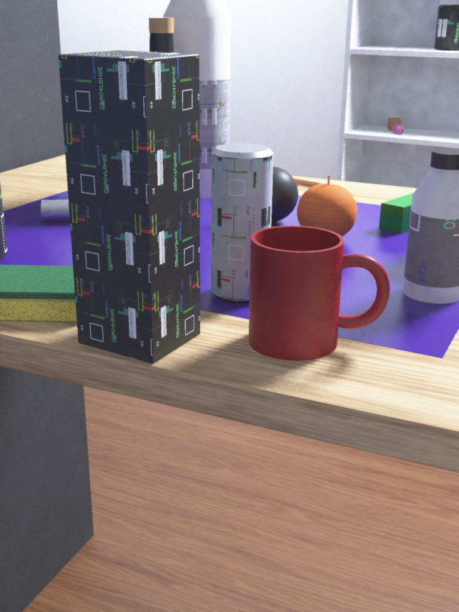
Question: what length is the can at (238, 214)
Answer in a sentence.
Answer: The true length of the can at (238, 214), not its pixel size, is 0.138 m.

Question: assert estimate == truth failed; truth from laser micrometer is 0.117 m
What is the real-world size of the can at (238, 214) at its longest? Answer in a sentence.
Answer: The span of the can at (238, 214) along its longest direction is 0.117 m.

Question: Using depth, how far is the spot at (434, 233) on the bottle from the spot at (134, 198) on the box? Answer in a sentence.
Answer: As the crow flies, the spot at (434, 233) on the bottle to the spot at (134, 198) on the box is 0.238 m.

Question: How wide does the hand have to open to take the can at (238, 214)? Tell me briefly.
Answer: In reality, the can at (238, 214) is 0.044 m wide.

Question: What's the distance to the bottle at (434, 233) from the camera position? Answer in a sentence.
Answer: Seen from the camera, the bottle at (434, 233) lies at a depth of 0.557 m.

